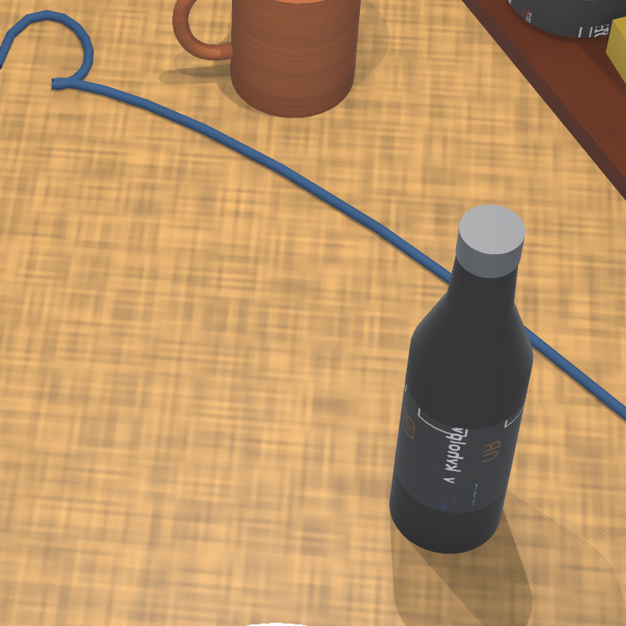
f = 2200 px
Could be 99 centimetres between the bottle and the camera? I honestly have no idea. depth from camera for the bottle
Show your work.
True size ≈ 5.8 cm
Edges: (407, 370), (527, 387)
Size in the image = √((527 − 407)² + (387 − 370)²) = 121 px
Distance from the camera = focal length × true size ÷ size in the image = 2200 × 5.8 ÷ 121 = 105.5 cm
